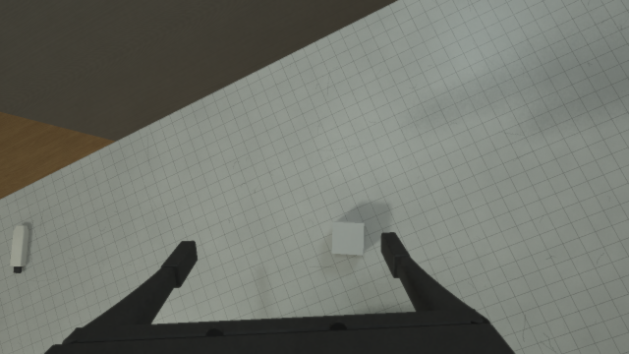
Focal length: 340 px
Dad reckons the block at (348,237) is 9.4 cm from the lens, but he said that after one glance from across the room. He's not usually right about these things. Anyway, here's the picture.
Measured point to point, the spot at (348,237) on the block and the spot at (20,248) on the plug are 33.1 cm apart.
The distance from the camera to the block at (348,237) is 26.1 cm.
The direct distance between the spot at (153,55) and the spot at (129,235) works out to 56.6 cm.
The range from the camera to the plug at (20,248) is 33.8 cm.
